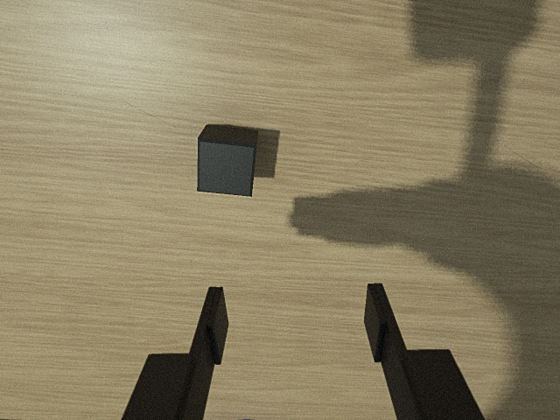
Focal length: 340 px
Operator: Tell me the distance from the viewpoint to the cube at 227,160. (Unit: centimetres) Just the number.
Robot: 16.8
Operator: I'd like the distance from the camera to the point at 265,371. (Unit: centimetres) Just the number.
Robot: 28.7
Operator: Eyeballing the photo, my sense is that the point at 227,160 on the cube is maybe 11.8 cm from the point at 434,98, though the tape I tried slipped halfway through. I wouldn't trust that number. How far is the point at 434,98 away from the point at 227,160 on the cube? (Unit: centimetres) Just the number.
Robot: 11.9
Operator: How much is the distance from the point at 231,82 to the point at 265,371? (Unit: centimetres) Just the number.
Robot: 23.2
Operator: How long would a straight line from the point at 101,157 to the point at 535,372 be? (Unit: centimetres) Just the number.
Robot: 38.9
